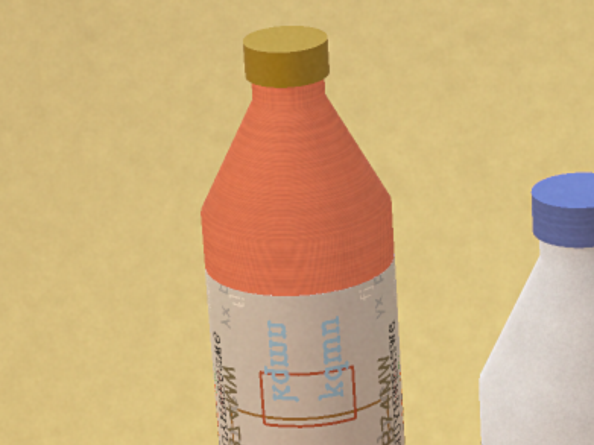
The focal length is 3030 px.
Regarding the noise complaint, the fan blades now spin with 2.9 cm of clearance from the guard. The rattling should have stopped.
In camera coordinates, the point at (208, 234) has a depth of 108.6 cm.
